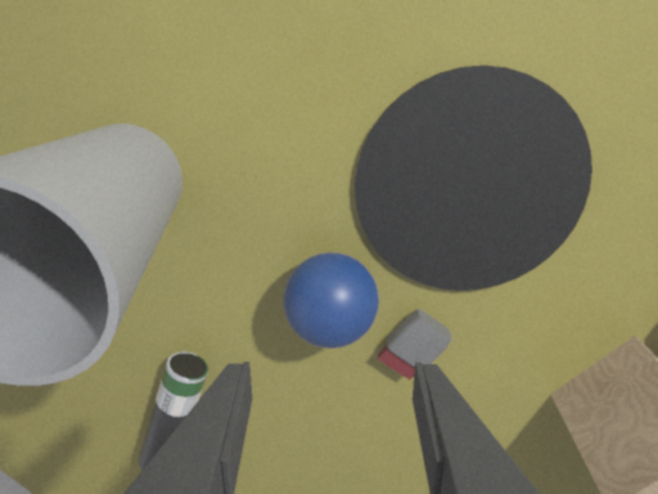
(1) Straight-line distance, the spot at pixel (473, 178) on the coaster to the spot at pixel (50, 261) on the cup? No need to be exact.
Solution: The 3D distance between the spot at pixel (473, 178) on the coaster and the spot at pixel (50, 261) on the cup comes to 18 cm.
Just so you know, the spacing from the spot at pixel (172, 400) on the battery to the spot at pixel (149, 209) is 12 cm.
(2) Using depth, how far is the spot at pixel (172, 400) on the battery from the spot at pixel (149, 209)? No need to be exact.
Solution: The vector from the spot at pixel (172, 400) on the battery to the spot at pixel (149, 209) has a length of 12 cm.
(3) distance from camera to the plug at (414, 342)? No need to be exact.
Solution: Seen from the camera, the plug at (414, 342) lies at a depth of 26 cm.
